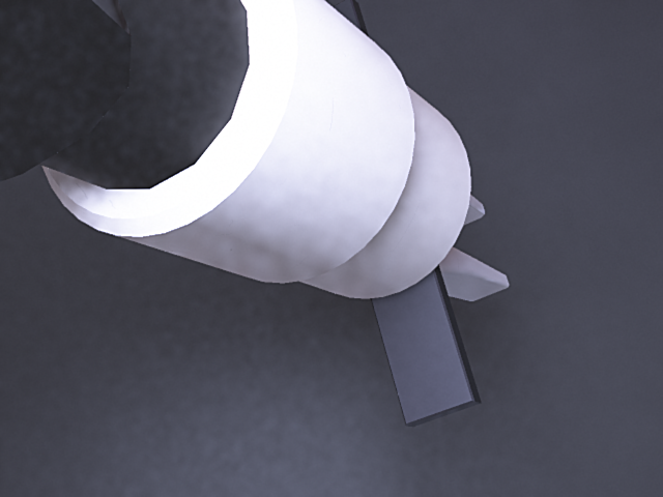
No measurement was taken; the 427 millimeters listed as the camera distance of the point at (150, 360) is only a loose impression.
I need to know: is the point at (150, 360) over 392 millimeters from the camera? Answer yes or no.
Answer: Yes.
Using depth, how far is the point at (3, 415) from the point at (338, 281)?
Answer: About 280 millimeters.
